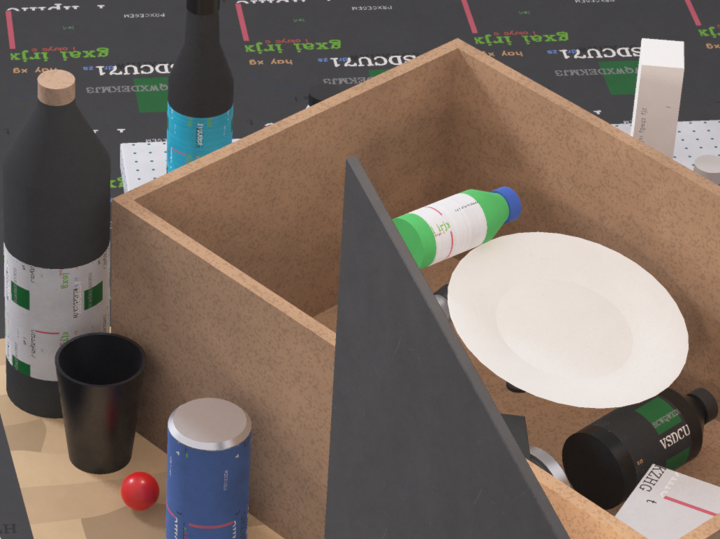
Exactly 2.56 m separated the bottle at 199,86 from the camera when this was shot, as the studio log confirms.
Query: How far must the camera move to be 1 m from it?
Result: 1.56 m
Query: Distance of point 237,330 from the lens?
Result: 2.25 m
